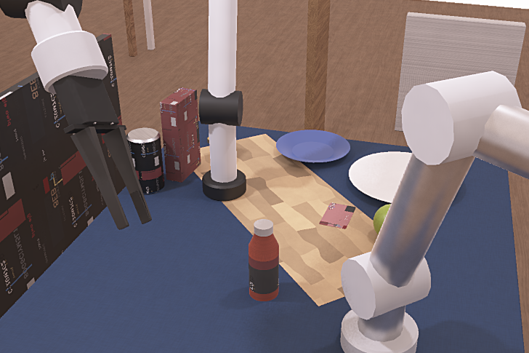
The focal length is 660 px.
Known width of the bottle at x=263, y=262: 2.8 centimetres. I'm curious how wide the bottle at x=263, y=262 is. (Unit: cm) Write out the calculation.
True size = 2.8 cm (from the question)
There's nothing to calculate: the width is 2.8 cm.
